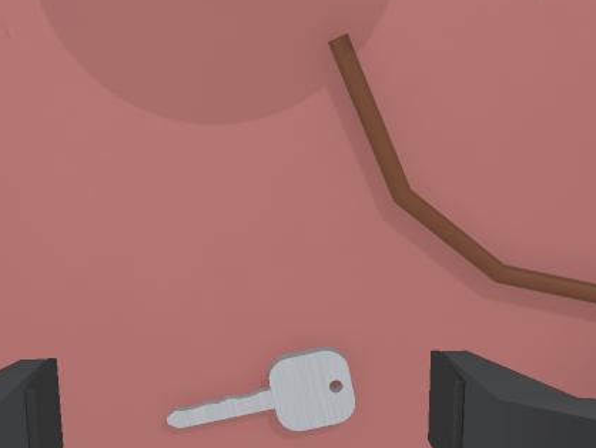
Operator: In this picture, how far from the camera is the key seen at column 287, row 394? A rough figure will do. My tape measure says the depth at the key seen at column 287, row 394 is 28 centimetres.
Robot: 28 centimetres
